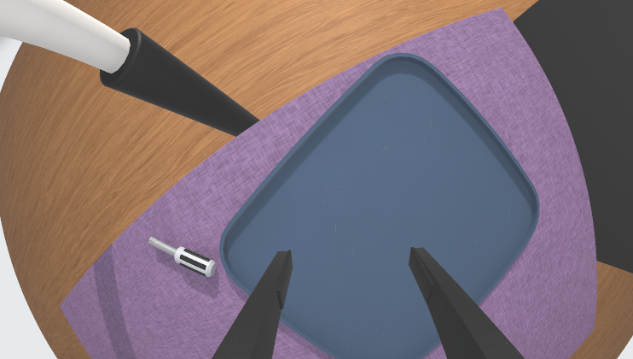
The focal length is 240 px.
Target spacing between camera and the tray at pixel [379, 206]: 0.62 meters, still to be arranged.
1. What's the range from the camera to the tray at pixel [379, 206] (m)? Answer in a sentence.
The depth is 0.221 metres.
